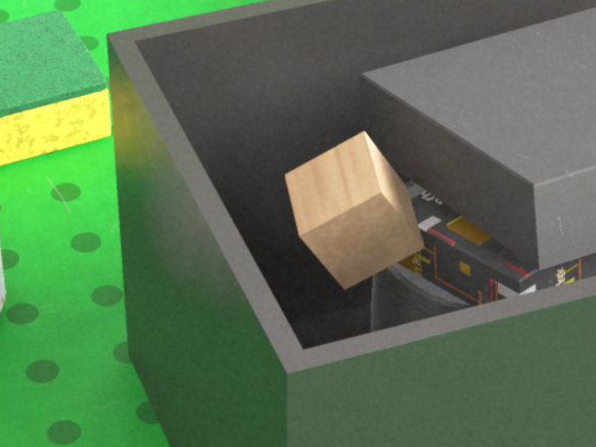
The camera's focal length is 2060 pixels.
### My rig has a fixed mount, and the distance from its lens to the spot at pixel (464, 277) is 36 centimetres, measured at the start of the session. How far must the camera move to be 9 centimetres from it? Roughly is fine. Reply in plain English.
That comes to 27 centimetres.

